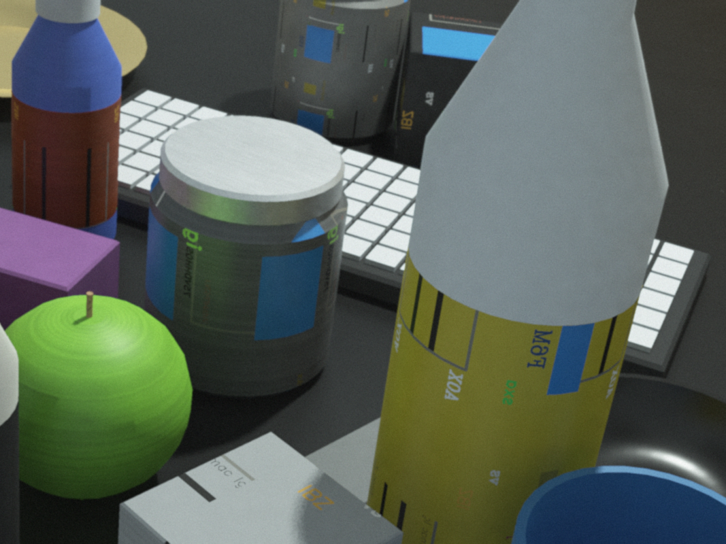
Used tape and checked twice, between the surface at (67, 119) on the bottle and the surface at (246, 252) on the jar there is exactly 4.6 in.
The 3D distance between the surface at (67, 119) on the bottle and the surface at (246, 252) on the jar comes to 4.6 in.
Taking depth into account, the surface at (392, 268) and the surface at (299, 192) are 4.4 in apart.
